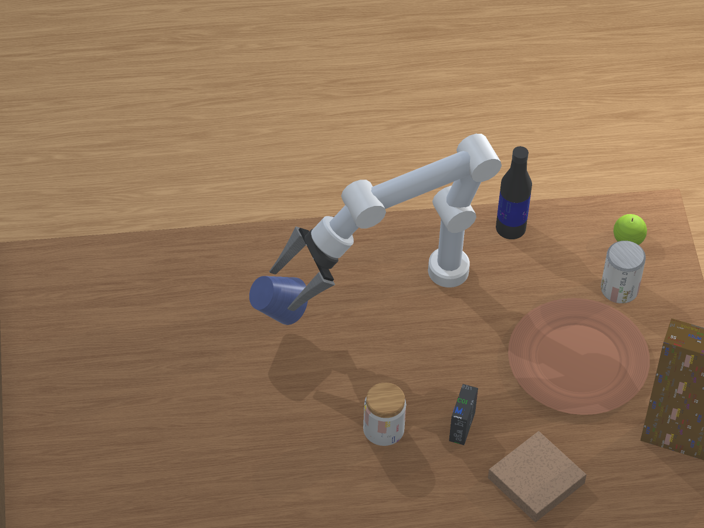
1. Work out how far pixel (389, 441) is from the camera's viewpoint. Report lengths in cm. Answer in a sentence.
It's about 401 cm away.
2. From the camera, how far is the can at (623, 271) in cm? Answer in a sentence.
I'd estimate 415 cm.
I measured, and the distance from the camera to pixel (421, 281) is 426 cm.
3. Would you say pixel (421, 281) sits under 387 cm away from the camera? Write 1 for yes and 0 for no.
0
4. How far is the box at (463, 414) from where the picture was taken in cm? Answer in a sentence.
The depth is 398 cm.
